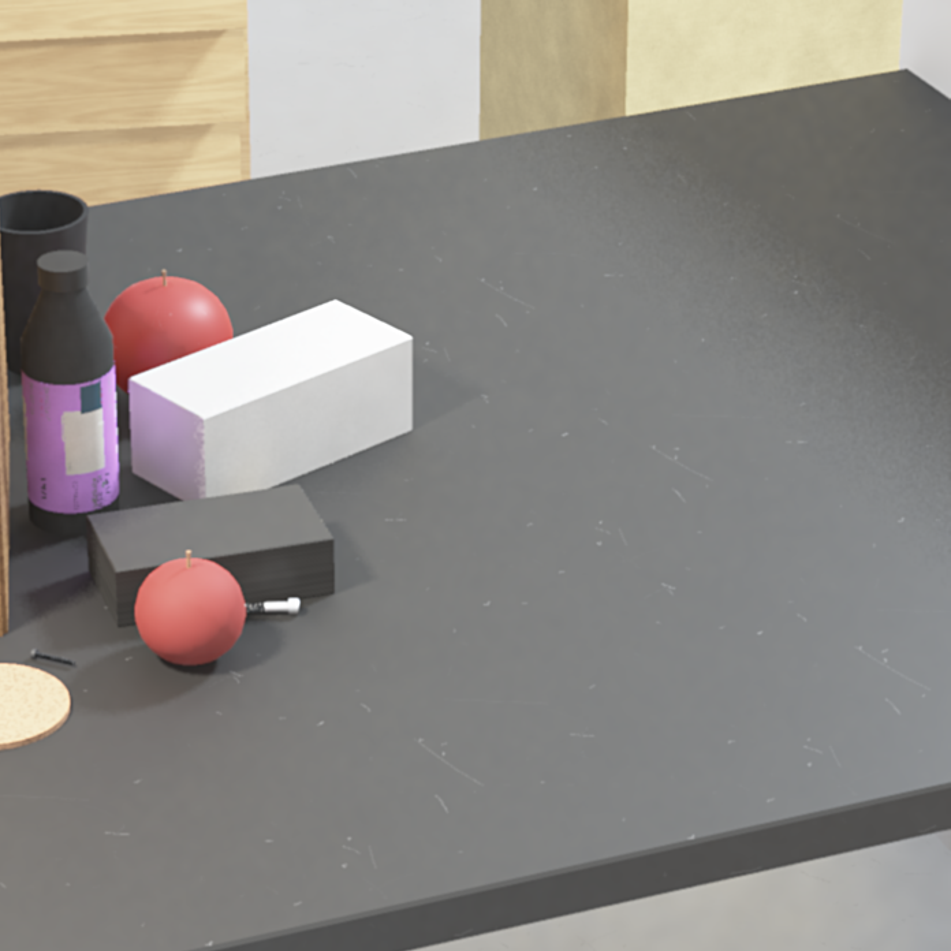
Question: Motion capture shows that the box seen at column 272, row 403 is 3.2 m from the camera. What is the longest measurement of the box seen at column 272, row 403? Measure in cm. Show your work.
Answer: Distance from the camera = 320.0 cm (your figure)
Opposite edges: (132, 458), (412, 352)
Size in the image = √((412 - 132)² + (458 - 352)²) = 299 px
Focal length ≈ 3970 px
Real size = distance from the camera · size in the image / focal length = 320.0 · 299 / 3970 = 24.1 cm
